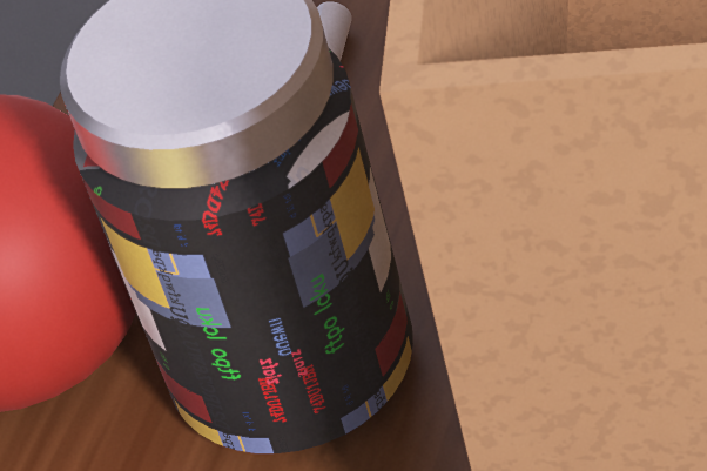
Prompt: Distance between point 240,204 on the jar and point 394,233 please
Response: Approximately 11.1 cm

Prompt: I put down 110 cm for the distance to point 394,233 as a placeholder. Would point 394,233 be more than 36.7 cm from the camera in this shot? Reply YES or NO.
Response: YES

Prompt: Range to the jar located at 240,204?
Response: Approximately 41.3 cm

